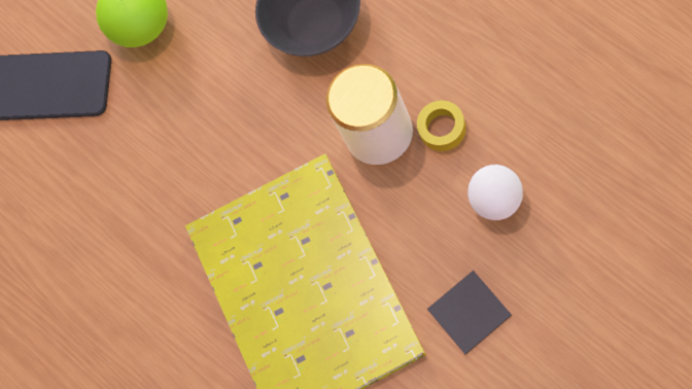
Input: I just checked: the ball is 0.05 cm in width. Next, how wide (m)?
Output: I think there's been a mix-up: it looks like 0.05 meters, not 0.05 cm.
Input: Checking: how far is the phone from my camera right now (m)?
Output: 1.73 meters
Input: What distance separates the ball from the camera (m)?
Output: 1.56 meters
